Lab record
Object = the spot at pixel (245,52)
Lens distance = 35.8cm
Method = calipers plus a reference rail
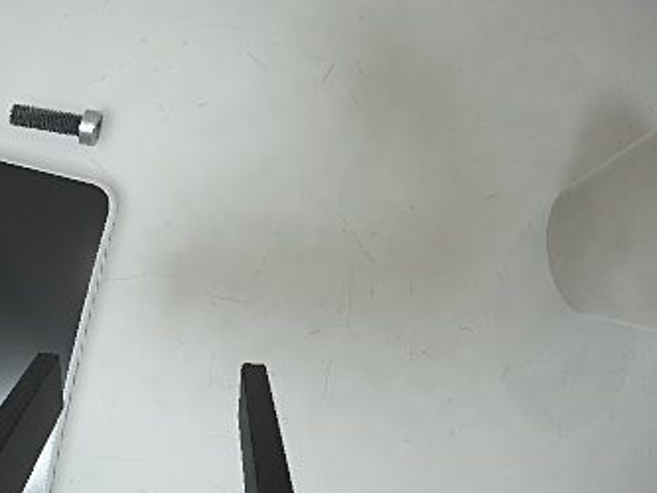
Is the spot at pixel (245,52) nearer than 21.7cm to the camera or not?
No

